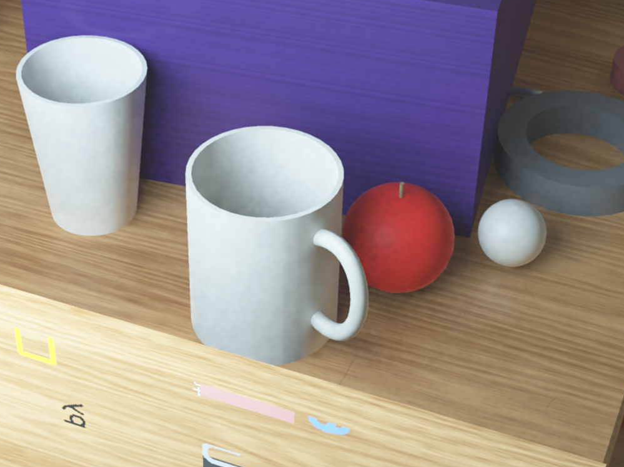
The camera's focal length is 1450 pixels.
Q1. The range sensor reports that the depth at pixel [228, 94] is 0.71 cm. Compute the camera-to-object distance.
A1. Roughly 92.2 cm. The 0.71 cm figure must have the wrong number or unit.

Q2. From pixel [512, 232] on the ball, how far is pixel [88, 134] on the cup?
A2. Around 26.6 cm.

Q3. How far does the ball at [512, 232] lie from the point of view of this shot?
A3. Around 89.4 cm.

